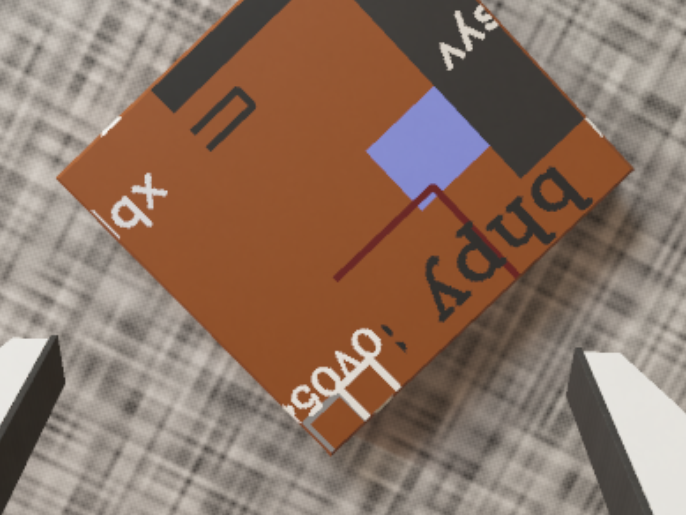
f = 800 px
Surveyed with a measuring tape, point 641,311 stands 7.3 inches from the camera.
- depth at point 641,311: 7.3 inches
